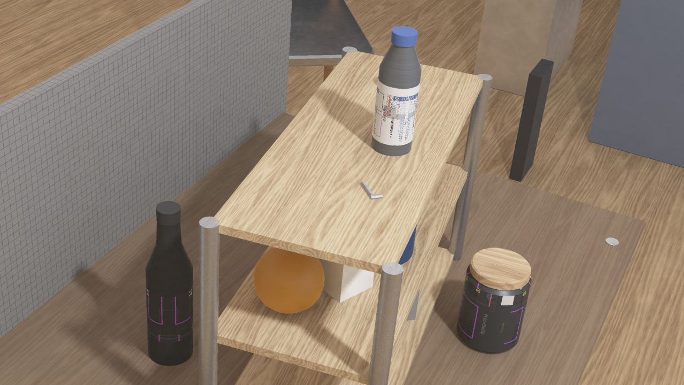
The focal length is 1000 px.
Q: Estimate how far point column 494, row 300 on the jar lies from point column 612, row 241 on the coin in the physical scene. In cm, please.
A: 40.4
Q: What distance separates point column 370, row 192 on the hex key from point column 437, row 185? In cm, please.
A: 34.6
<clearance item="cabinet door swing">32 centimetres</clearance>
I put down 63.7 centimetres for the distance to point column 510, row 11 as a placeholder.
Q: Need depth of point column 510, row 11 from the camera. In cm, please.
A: 338.8
